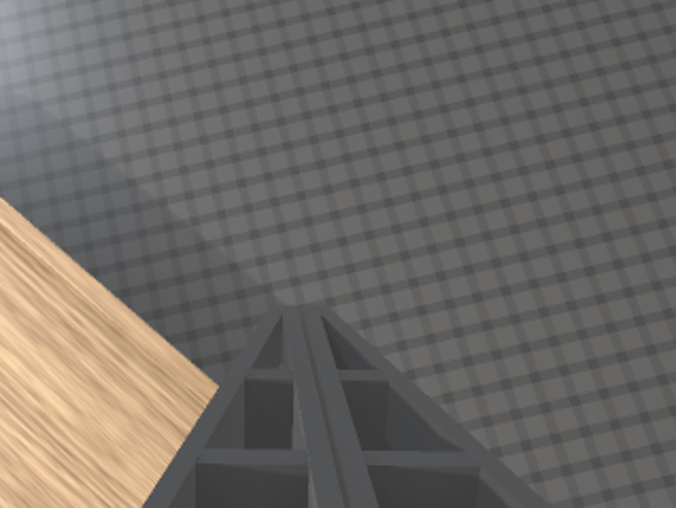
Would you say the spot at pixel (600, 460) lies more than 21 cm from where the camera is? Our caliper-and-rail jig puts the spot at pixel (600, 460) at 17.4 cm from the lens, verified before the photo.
No
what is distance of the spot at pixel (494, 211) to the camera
18.3 cm
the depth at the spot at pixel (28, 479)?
16.1 cm
